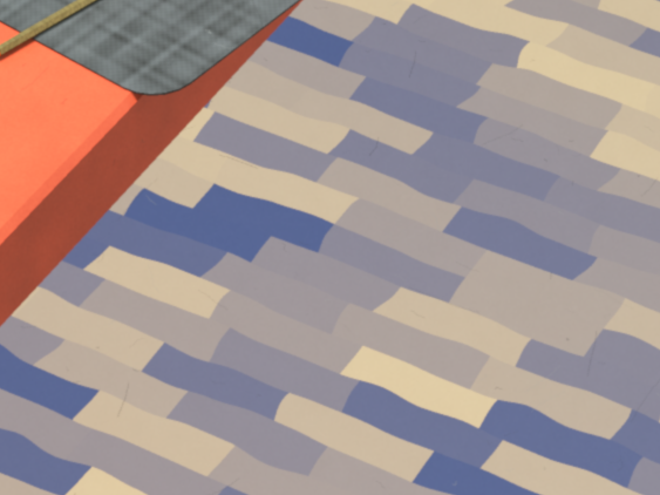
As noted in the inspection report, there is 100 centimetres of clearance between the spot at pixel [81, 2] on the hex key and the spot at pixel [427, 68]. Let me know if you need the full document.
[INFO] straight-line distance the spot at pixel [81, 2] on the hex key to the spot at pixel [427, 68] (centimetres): 100
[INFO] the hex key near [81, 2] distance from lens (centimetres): 65
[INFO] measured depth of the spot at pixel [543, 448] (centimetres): 143
